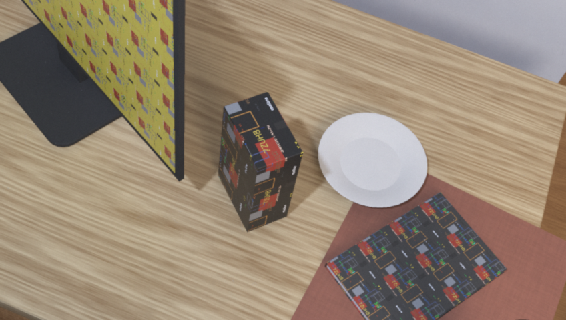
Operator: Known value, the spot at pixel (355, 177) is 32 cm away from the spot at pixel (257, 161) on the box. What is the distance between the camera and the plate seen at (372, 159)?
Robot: 148 cm
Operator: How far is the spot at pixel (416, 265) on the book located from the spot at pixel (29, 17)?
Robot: 92.9 cm
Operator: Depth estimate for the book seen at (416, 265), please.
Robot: 135.9 cm
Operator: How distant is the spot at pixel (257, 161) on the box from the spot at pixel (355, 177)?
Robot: 32 cm
